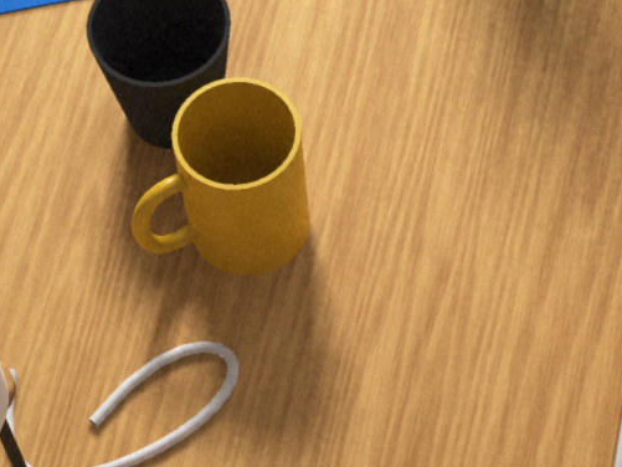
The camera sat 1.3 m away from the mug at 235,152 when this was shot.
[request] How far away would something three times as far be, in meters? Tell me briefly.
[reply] It works out to 3.9 m.
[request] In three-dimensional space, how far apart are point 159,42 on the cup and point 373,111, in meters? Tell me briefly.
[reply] Straight line: 0.14 m.
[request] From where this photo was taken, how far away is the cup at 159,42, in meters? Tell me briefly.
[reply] The depth is 1.34 m.
